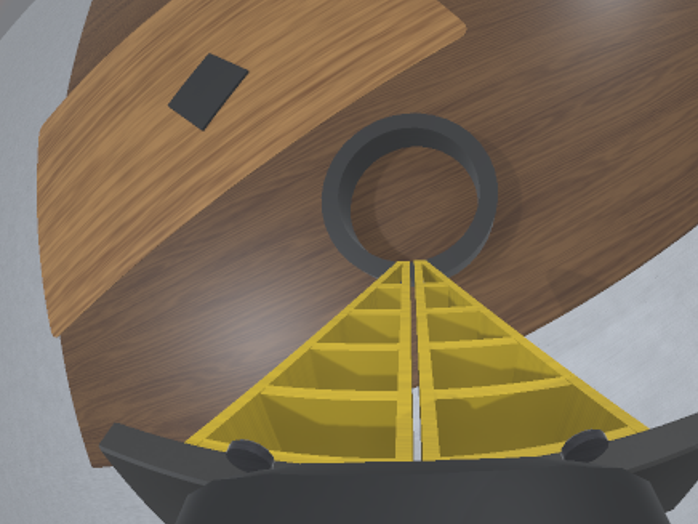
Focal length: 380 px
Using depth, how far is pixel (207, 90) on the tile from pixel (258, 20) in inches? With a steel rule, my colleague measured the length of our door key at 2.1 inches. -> about 3.3 inches
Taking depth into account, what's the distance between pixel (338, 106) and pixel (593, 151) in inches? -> about 6.7 inches
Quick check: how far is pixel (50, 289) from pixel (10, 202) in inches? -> about 87.7 inches
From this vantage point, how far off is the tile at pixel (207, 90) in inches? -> about 11.1 inches
